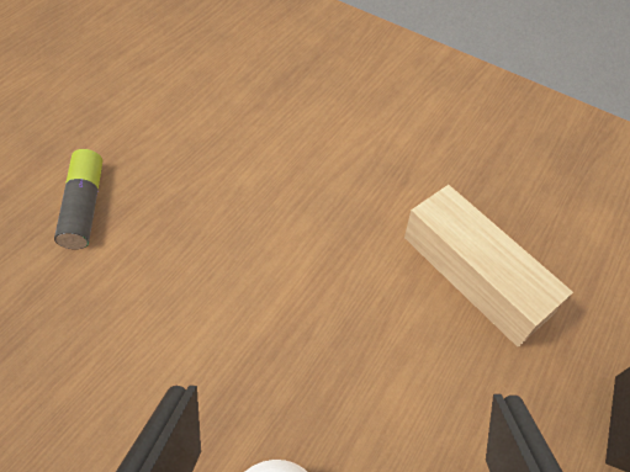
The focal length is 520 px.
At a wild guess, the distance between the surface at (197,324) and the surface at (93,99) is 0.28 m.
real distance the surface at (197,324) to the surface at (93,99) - 0.21 m.
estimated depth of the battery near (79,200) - 0.32 m.
